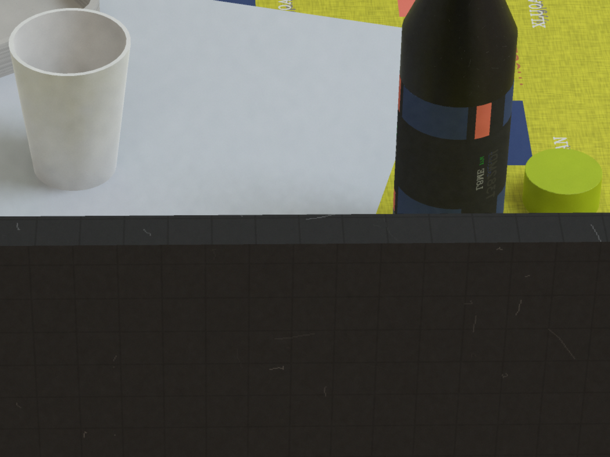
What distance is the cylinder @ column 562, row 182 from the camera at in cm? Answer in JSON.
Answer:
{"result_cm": 188.4}
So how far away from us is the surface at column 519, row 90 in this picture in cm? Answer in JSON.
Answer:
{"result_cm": 202}
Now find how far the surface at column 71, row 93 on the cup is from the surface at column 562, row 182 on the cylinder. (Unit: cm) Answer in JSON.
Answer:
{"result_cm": 35.1}
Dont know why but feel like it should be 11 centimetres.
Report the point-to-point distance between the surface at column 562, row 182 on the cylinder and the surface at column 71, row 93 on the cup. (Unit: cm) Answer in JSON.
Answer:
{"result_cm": 35.1}
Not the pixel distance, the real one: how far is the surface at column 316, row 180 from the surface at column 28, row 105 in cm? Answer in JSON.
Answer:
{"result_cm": 21.6}
